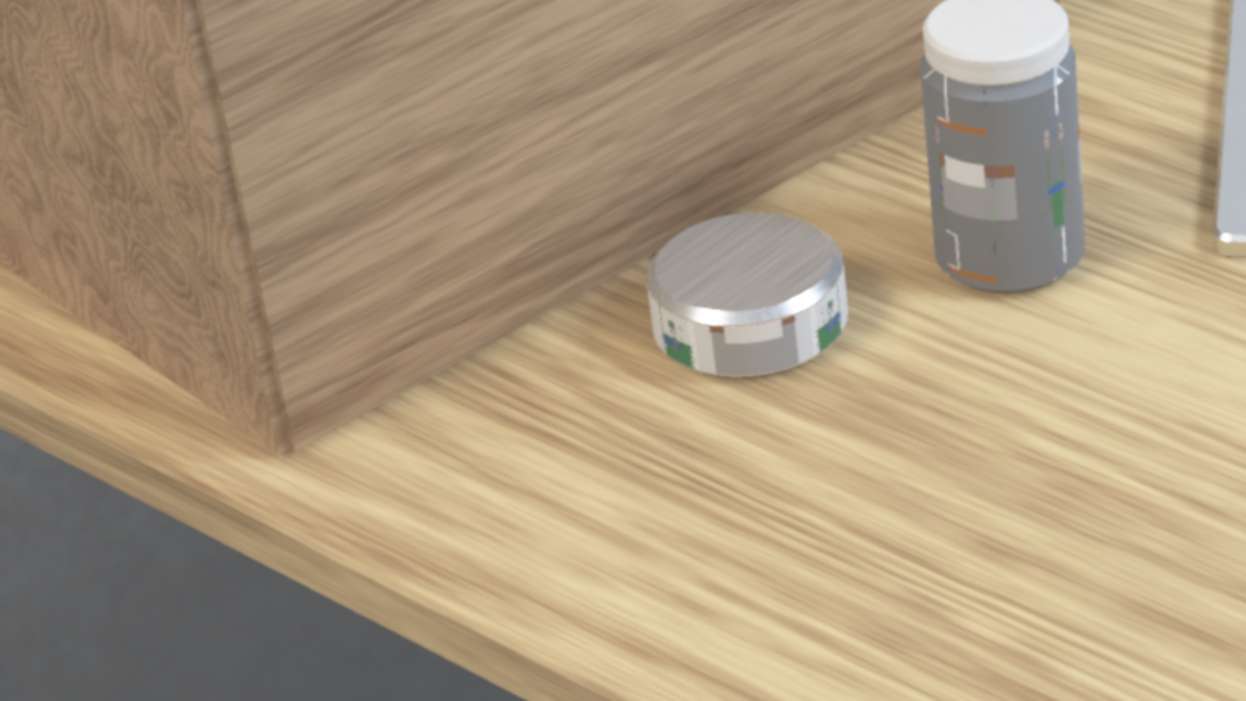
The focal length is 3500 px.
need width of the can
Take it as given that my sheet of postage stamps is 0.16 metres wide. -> approx. 0.08 metres
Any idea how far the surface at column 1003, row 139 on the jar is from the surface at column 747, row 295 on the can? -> approx. 0.13 metres
